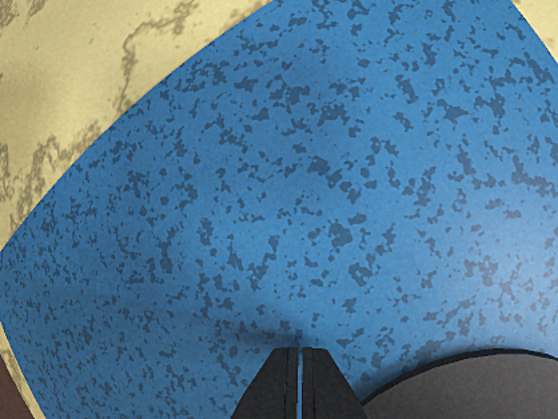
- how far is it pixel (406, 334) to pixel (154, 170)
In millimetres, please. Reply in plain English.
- The 3D distance between pixel (406, 334) and pixel (154, 170) comes to 83 millimetres.
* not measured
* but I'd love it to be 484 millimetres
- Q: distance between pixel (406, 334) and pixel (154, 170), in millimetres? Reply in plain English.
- A straight line from pixel (406, 334) to pixel (154, 170) would be 83 millimetres long.
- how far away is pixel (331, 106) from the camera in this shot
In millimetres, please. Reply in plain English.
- Relative to the camera, pixel (331, 106) sits at a depth of 85 millimetres.
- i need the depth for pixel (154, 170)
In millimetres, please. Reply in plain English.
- The camera sees pixel (154, 170) at a depth of 100 millimetres.
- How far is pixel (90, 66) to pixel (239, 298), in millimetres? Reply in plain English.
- The 3D distance between pixel (90, 66) and pixel (239, 298) comes to 100 millimetres.
